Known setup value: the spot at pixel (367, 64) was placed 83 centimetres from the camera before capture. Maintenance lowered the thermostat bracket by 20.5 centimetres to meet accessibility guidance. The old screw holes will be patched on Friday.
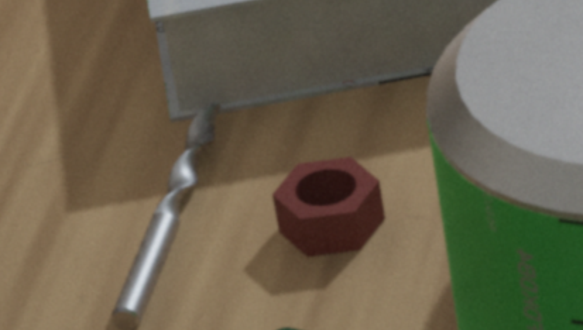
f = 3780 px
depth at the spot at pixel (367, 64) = 83 centimetres
